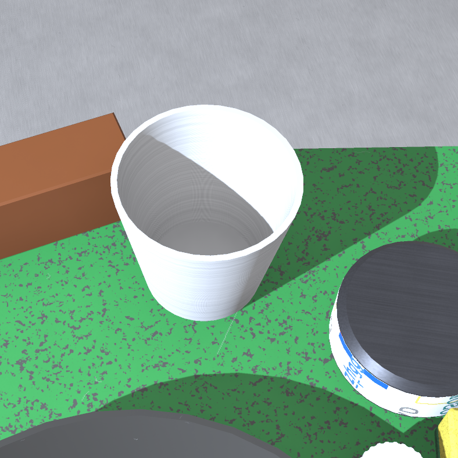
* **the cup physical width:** 8.6 cm
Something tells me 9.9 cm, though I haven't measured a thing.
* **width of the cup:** 8.6 cm
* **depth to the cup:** 48.3 cm
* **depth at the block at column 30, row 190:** 44.8 cm
